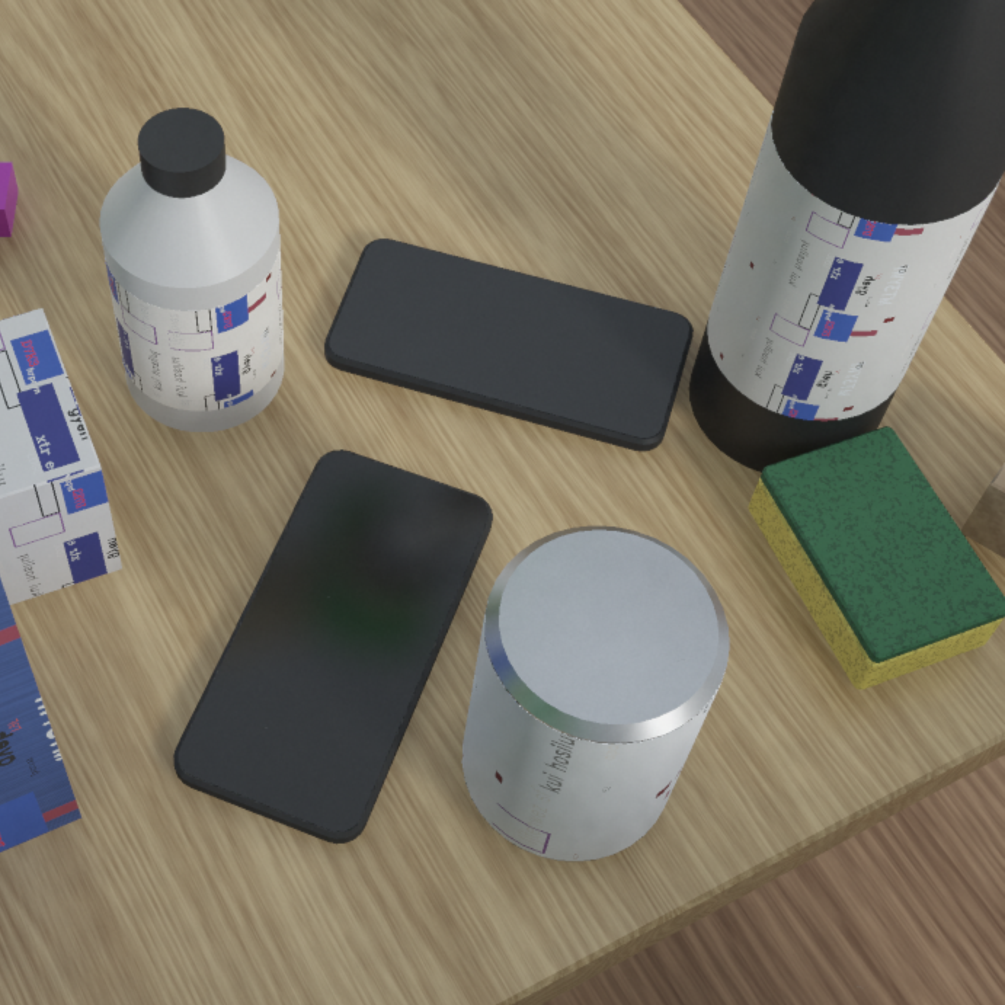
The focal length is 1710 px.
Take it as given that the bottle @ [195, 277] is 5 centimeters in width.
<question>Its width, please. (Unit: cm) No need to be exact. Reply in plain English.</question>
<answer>I'll go with the given 5 centimeters.</answer>
